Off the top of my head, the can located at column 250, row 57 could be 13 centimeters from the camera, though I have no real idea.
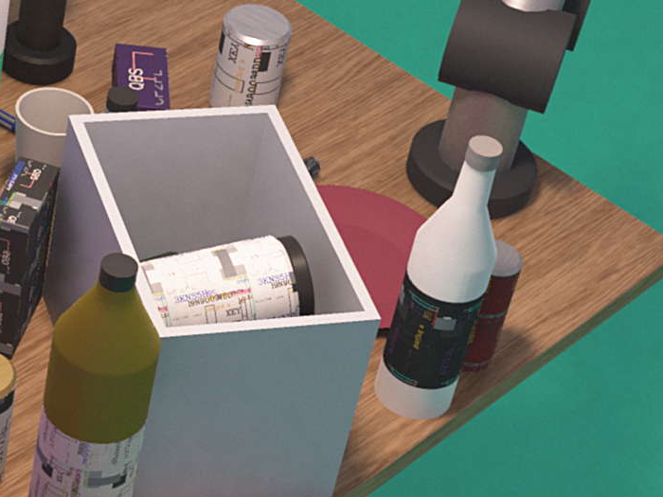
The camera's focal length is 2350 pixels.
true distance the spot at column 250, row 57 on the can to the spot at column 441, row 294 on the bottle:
46 centimeters.
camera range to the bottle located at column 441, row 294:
213 centimeters.
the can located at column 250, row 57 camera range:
248 centimeters.
